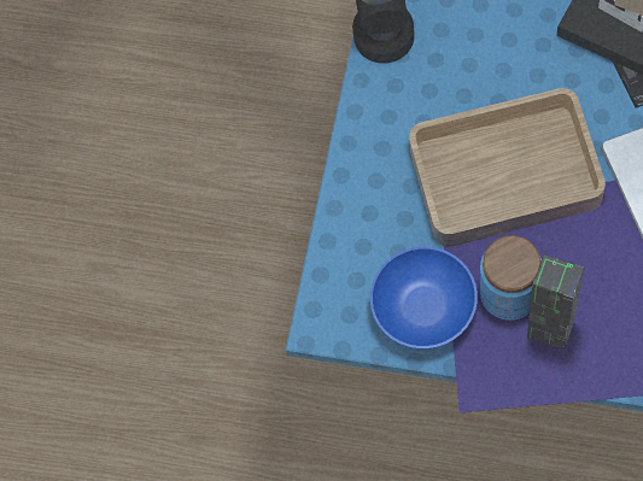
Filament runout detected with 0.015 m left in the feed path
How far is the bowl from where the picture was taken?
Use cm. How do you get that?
Physical span ≈ 12.9 cm
Endpoints: (370, 298), (477, 298)
Apparent span = 477 - 370 = 107 px
Focal length ≈ 1640 px
Distance = focal length · physical span / apparent span = 1640 · 12.9 / 107 = 197.7 cm
